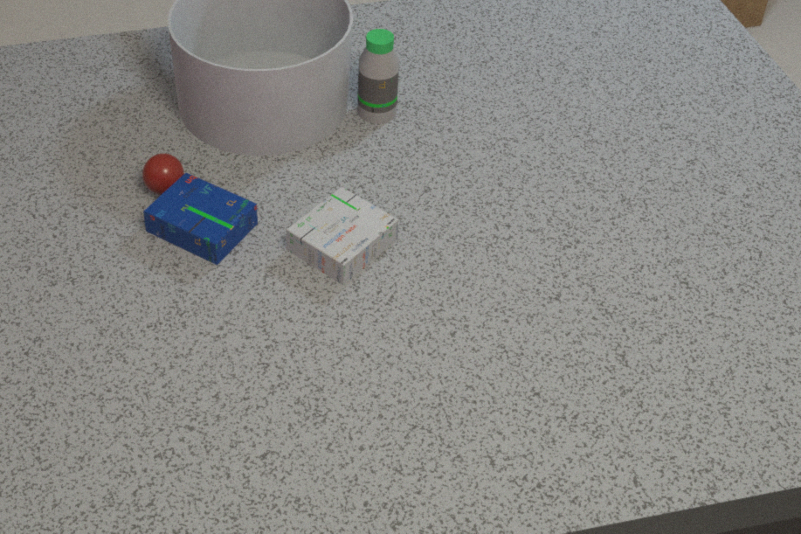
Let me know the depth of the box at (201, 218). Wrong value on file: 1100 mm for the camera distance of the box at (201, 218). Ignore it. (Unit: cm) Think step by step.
Real size: about 9.4 cm
Opposite edges: (159, 197), (243, 237)
Size in pixels = sqrt((243 - 159)^2 + (237 - 197)^2) = 93 px
Focal length: about 1170 px
Depth = focal length * real size / size in pixels = 1170 * 9.4 / 93 = 118.3 cm
